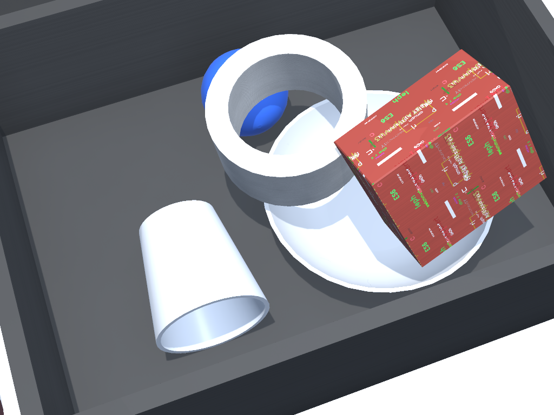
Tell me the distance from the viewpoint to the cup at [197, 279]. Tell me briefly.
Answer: I'd estimate 553 millimetres.
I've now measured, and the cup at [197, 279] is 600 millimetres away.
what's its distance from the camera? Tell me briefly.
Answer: 600 millimetres from the camera.
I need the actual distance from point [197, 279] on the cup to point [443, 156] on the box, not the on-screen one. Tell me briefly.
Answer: I get 185 millimetres.
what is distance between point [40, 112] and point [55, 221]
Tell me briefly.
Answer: Straight line: 99 millimetres.
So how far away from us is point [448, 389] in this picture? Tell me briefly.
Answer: Depth: 648 millimetres.
